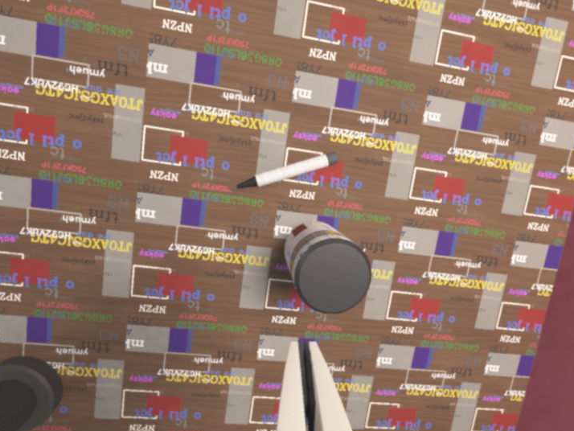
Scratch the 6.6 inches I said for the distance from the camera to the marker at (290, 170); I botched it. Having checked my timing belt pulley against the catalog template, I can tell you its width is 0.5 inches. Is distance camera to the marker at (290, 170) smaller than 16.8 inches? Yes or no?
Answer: yes
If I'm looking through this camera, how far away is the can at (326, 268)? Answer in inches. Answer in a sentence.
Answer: It's about 10.5 inches away.
